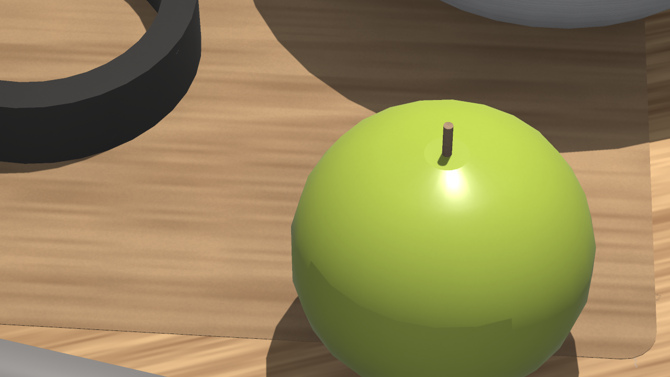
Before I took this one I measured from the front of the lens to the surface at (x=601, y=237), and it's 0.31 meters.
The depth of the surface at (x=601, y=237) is 0.31 meters.
